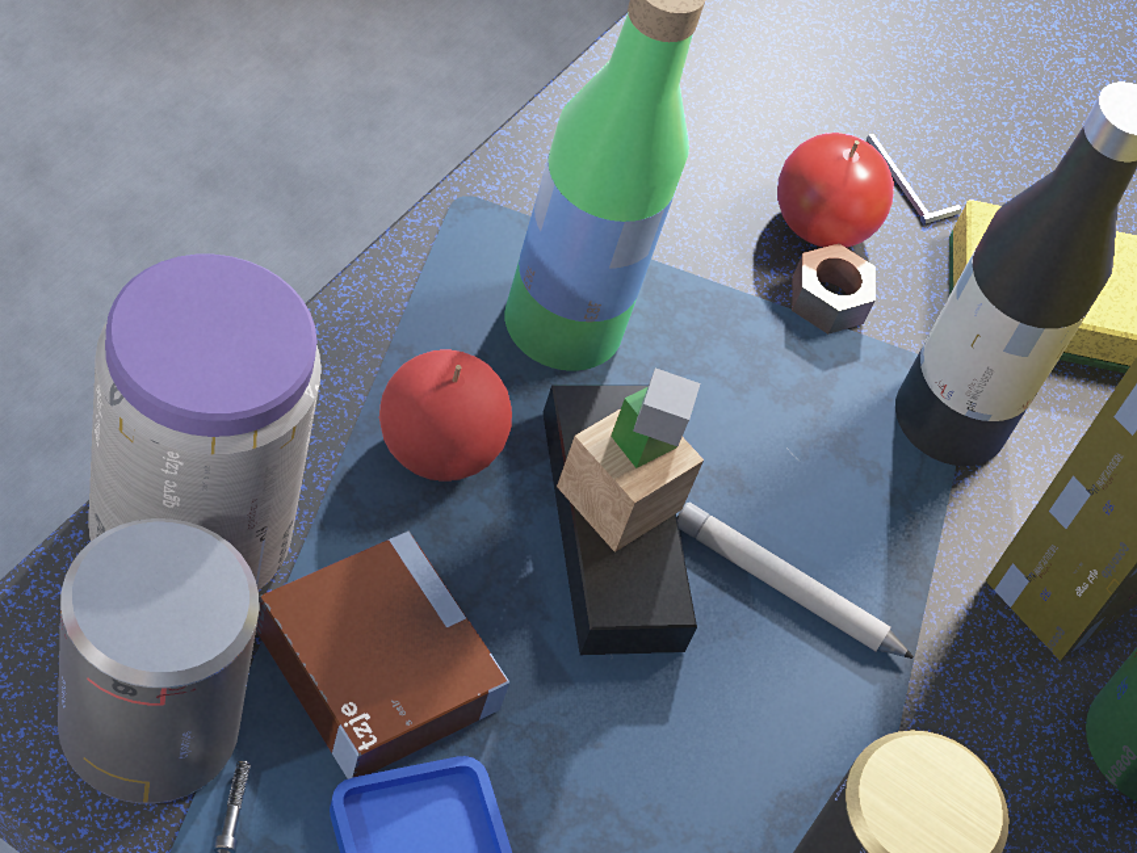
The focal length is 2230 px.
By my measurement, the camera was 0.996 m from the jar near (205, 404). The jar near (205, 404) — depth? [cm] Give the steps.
Depth ≈ 99.6 cm (as stated)
No estimate is needed, so the answer is 99.6 cm.
